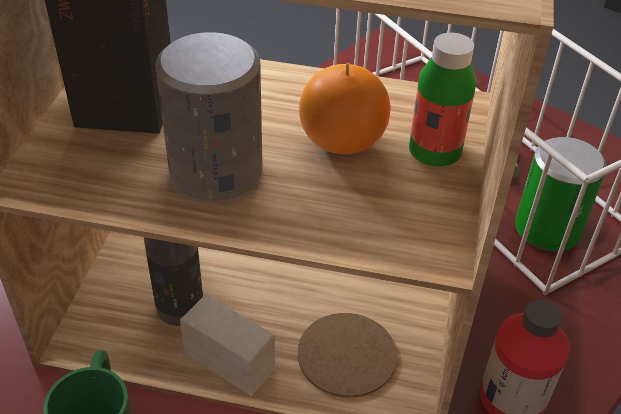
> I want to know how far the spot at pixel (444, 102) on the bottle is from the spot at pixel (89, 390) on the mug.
It comes to 0.386m.
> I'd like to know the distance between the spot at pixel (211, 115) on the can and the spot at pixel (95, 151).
It comes to 0.15m.
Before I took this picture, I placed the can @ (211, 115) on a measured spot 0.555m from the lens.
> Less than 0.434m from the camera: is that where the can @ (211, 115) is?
no
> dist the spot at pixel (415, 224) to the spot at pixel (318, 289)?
It comes to 0.25m.
